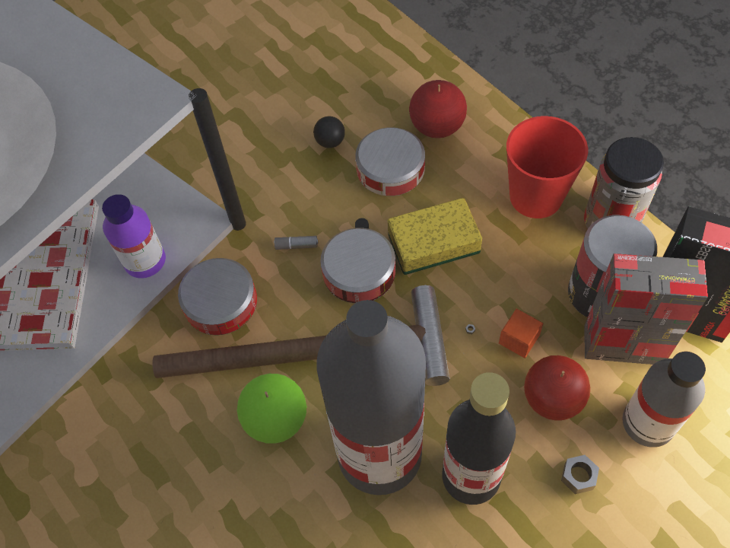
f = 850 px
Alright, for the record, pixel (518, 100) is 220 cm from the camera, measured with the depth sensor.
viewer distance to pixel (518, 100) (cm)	220
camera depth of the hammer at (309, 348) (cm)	102
